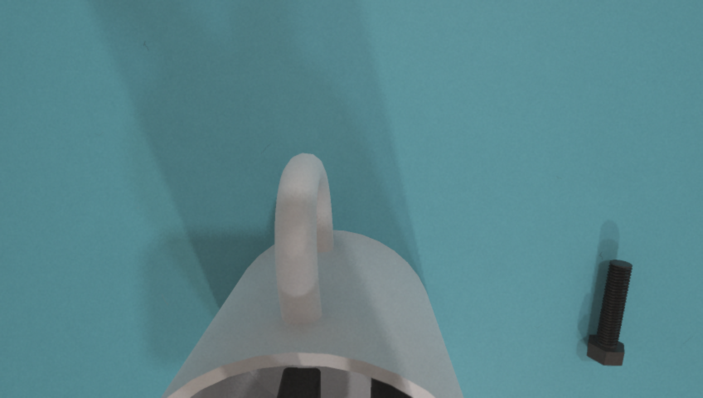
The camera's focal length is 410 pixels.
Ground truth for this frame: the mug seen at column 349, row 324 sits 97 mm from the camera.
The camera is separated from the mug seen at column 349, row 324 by 97 mm.
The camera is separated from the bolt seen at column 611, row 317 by 161 mm.
